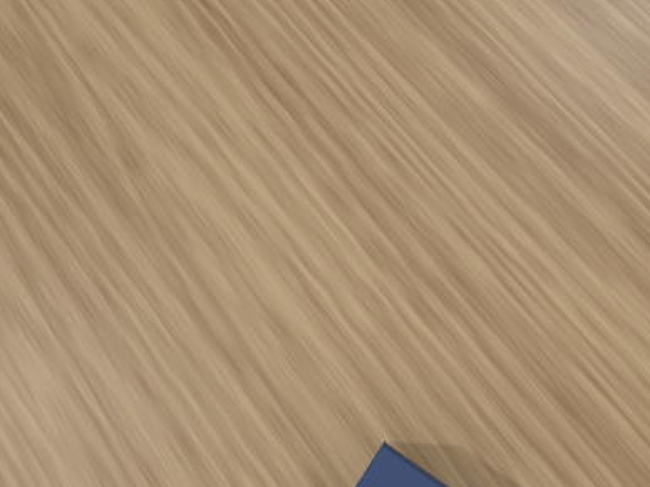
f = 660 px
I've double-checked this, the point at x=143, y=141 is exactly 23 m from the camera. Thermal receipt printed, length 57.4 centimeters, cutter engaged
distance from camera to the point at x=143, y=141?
That 23 m doesn't fit this picture. I'd estimate 23.1 centimeters.
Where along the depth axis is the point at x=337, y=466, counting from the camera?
Close to 19.8 centimeters.
